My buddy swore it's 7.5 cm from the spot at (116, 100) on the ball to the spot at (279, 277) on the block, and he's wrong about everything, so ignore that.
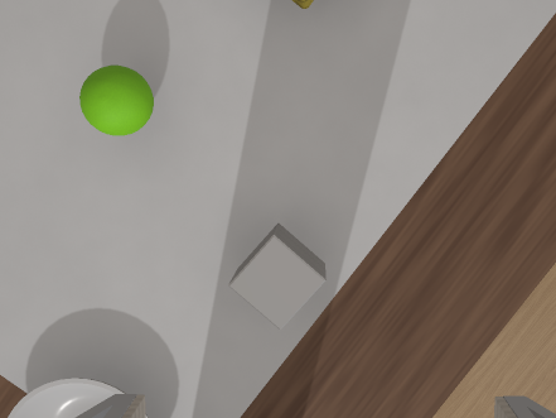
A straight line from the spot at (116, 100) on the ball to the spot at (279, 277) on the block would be 13 cm long.
